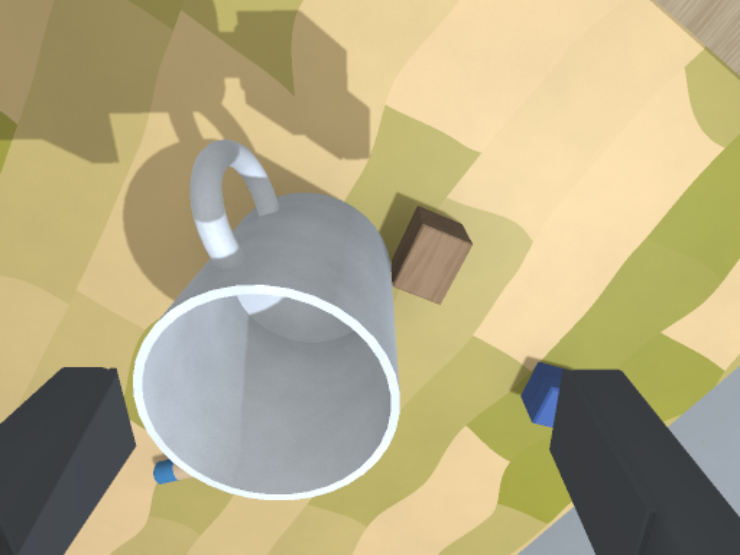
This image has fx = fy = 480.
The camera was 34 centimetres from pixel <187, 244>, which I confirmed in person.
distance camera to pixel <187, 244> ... 34 centimetres
